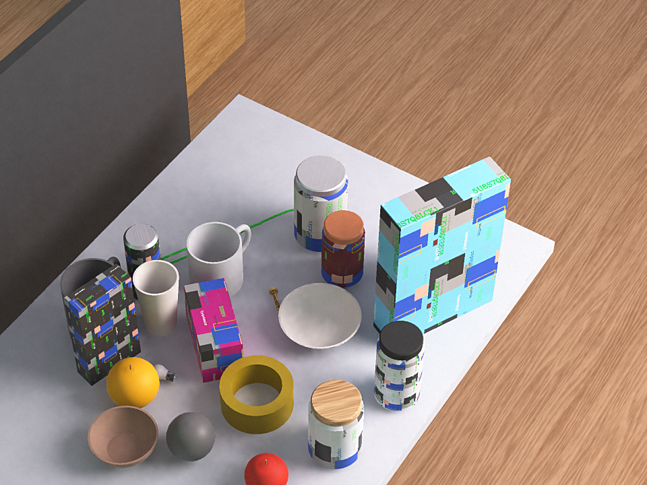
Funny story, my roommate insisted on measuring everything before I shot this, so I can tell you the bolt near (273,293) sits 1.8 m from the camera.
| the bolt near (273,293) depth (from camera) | 1.8 m |
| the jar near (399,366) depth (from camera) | 1.6 m |
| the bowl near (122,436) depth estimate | 1.7 m |
